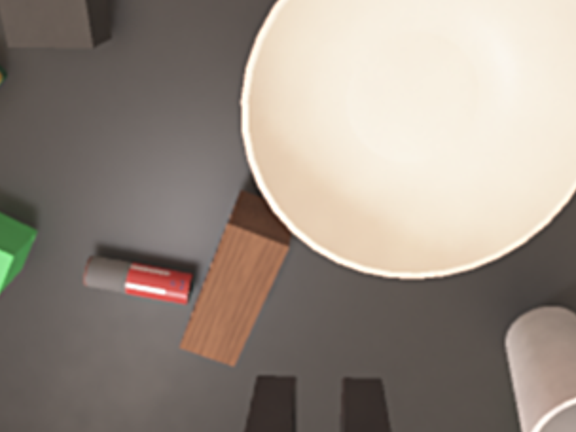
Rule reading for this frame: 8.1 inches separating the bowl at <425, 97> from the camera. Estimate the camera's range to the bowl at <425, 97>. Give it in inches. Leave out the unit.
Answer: 8.1
